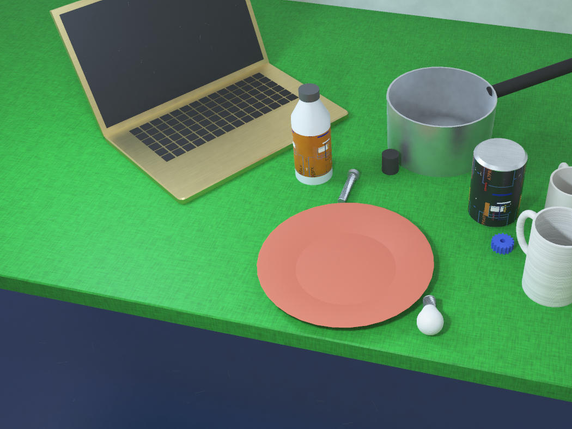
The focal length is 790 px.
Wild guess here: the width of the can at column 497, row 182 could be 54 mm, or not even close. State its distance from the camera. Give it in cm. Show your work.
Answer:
Physical span: about 7.2 cm
Opposite edges: (470, 179), (523, 186)
Span in the image = sqrt((523 - 470)^2 + (186 - 179)^2) = 53 px
Distance from the camera = focal length * physical span / span in the image = 790 * 7.2 / 53 = 107.3 cm
